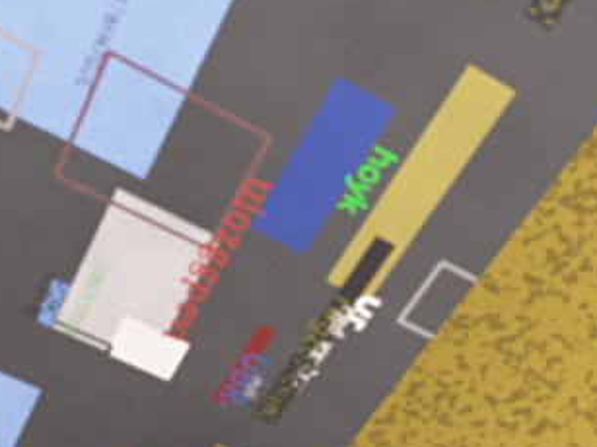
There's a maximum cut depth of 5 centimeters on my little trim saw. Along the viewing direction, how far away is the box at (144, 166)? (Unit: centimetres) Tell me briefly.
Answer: Approximately 15 centimeters.
